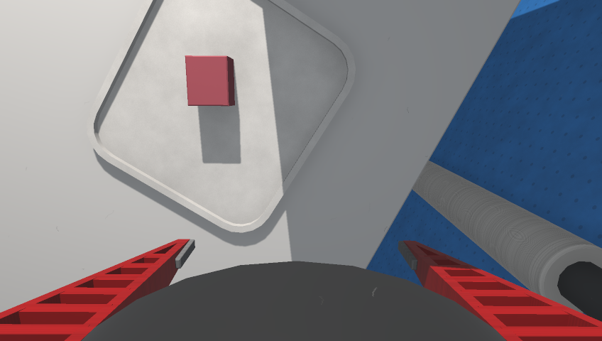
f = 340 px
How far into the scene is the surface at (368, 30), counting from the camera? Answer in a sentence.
That's 362 millimetres.

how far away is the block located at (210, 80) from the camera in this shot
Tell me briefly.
Looks like 340 millimetres.

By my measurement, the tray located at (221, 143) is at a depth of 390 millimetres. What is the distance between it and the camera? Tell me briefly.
390 millimetres from the camera.

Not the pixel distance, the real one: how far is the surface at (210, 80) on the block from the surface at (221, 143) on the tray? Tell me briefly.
75 millimetres

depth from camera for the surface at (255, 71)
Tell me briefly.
Depth: 373 millimetres.

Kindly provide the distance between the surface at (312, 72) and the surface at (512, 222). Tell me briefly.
362 millimetres

